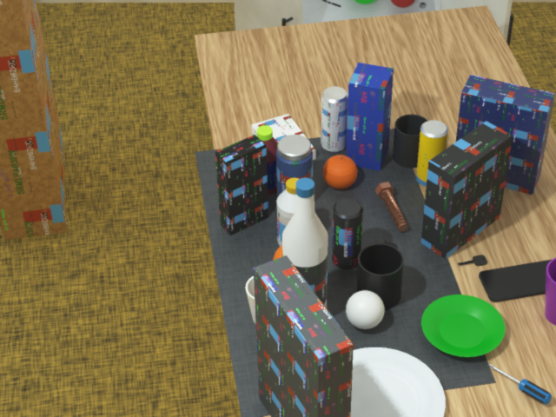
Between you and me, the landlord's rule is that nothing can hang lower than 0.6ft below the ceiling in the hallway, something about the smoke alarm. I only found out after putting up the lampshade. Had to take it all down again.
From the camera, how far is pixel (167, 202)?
11.7ft
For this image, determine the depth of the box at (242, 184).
7ft
